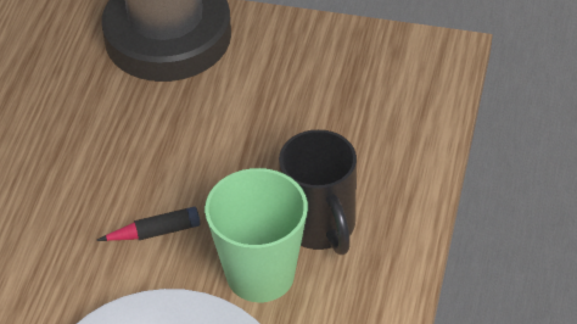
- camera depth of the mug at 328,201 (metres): 1.3
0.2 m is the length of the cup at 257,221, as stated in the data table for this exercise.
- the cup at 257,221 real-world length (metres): 0.2
